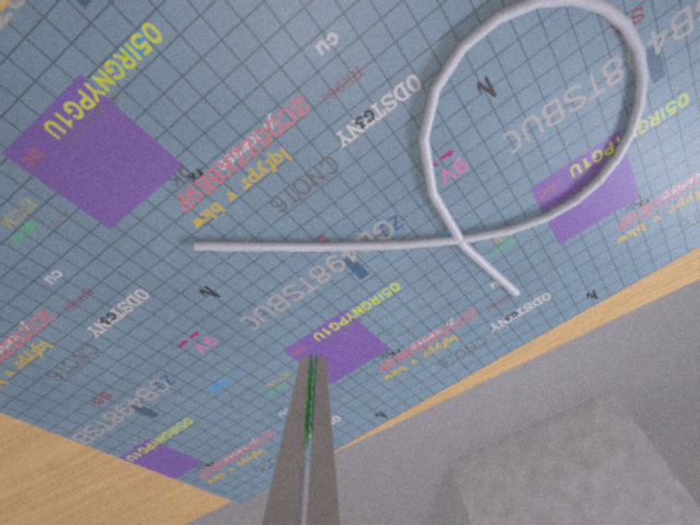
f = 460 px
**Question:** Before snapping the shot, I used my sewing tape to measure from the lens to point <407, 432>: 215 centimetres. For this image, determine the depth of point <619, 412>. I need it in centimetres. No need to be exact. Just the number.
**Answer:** 215

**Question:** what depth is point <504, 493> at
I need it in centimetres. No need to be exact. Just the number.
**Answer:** 217

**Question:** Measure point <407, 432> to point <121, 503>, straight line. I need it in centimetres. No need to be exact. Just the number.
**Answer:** 192

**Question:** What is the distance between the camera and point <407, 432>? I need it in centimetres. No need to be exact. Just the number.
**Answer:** 215

